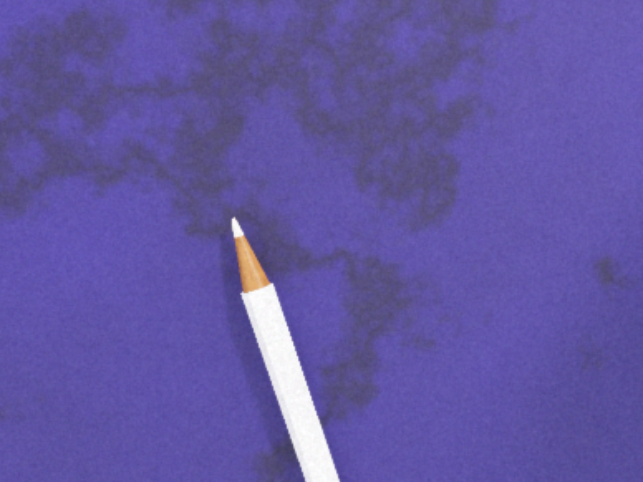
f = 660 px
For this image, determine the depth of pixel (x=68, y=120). 15.8 cm
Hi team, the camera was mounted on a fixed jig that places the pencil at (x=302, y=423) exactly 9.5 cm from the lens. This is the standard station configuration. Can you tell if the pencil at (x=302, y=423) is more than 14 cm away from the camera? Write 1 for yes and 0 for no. 0
